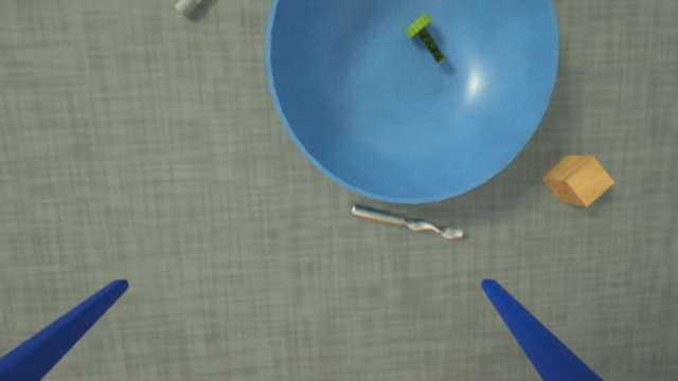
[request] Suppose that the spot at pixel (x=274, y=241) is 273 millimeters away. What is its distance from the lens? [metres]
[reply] 0.273 meters
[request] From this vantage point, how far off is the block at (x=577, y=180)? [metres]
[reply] 0.252 meters
